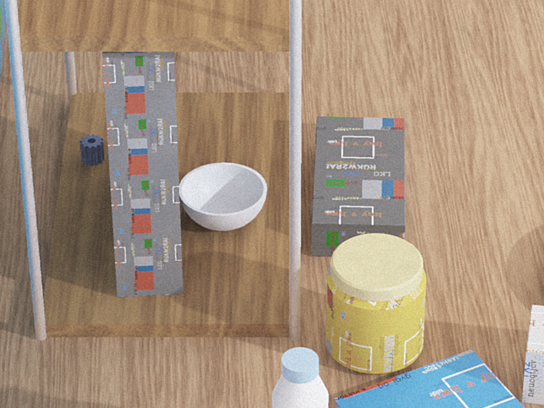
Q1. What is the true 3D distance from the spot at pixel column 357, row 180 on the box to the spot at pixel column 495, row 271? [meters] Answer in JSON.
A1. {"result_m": 0.16}

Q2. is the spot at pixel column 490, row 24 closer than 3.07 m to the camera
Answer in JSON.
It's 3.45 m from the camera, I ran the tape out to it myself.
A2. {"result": false}

